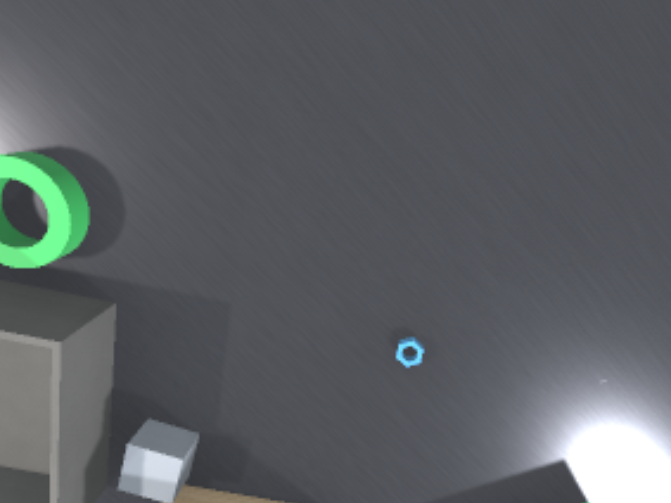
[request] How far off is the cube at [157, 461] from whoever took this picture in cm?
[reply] It's about 35.4 centimeters away.
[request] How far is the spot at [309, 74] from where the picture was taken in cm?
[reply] 33.1 centimeters, roughly.
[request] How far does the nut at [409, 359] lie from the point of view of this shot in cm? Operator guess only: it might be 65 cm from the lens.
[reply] 35.1 centimeters or so.
